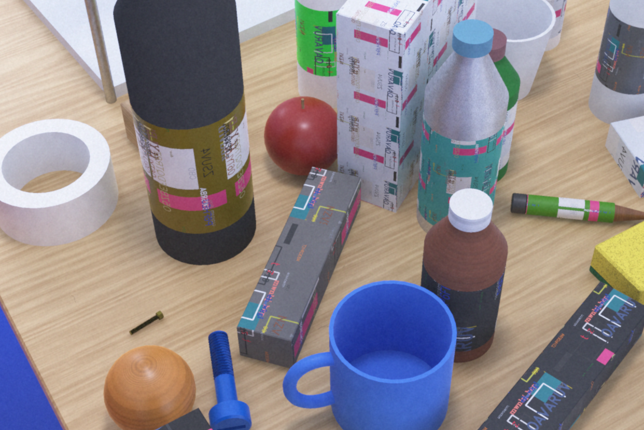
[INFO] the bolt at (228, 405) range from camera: 78cm.
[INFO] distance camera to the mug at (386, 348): 84cm.
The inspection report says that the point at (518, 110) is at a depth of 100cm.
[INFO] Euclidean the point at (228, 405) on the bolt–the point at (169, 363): 5cm.
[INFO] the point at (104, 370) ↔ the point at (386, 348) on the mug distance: 21cm.
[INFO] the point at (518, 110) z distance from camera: 100cm.
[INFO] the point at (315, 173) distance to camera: 90cm.
